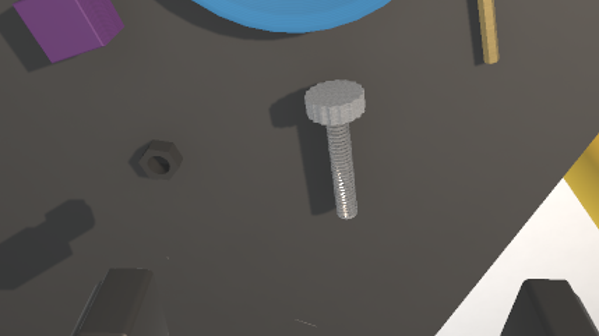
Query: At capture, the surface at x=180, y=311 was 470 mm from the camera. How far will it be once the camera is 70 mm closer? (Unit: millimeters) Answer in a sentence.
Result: It works out to 400 mm.
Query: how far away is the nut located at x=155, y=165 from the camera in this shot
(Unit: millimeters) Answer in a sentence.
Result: It's 361 mm away.
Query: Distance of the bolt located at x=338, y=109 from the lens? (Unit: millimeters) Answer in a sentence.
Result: The camera is 290 mm from the bolt located at x=338, y=109.
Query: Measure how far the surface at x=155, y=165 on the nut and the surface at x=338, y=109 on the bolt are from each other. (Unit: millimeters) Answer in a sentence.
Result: I get 154 mm.
